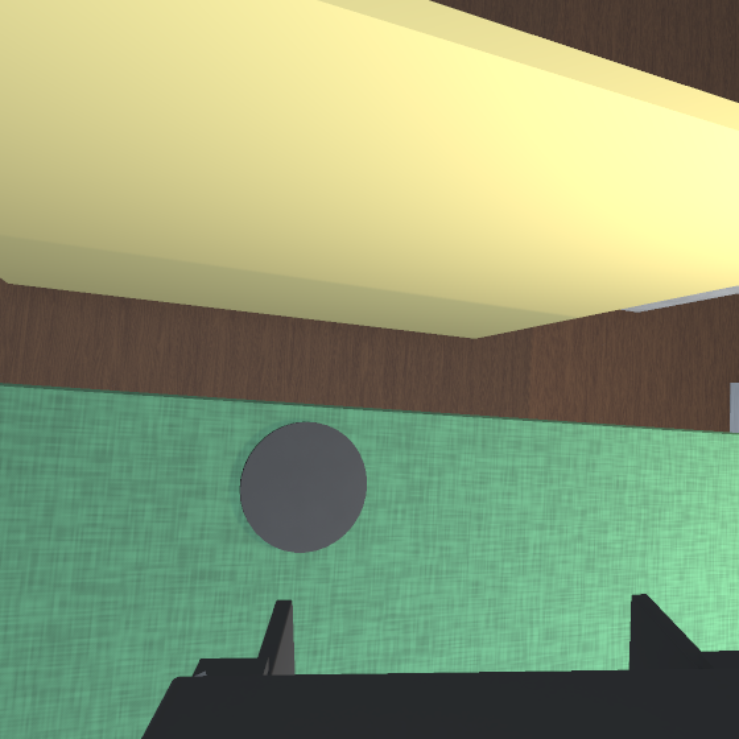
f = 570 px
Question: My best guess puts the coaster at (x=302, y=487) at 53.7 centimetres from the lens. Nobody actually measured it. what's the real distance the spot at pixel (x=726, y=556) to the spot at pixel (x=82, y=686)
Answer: ~54.5 centimetres

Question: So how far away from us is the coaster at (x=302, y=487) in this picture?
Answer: ~40 centimetres

